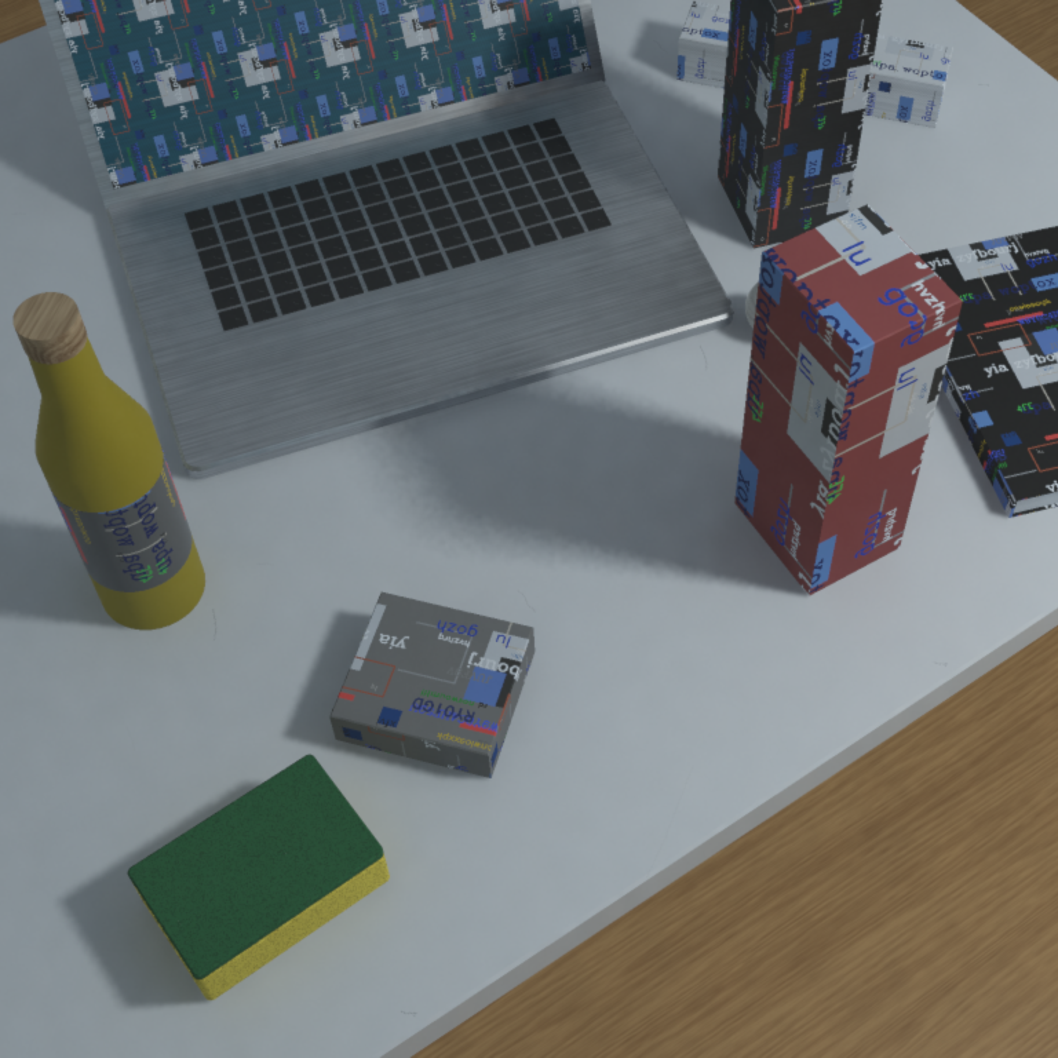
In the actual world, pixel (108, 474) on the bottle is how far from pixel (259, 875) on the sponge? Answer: 213 mm.
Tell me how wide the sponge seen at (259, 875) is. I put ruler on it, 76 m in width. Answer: 76 m can't be right. It looks like about 76 mm.
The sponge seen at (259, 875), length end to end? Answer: 108 mm.
